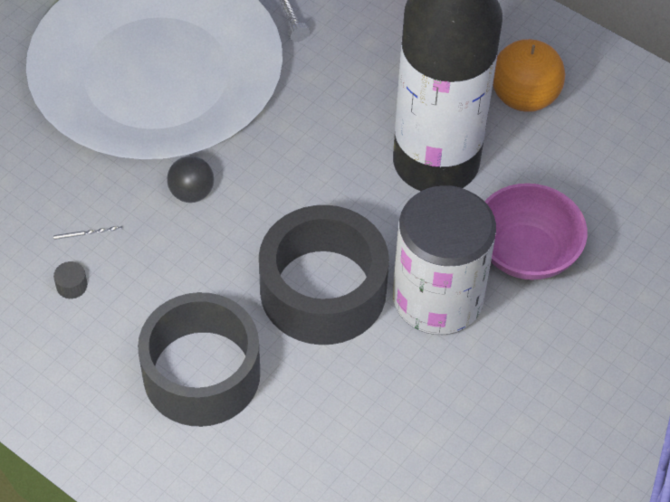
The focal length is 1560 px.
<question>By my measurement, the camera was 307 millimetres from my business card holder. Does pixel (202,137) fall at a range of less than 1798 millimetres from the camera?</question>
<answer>Yep</answer>
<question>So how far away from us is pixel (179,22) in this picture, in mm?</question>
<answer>1430</answer>
